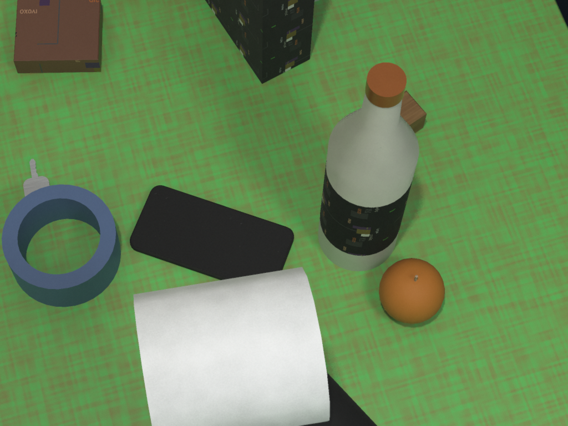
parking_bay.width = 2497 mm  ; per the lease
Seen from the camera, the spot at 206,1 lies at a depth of 1331 mm.
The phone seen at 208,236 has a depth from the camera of 1218 mm.
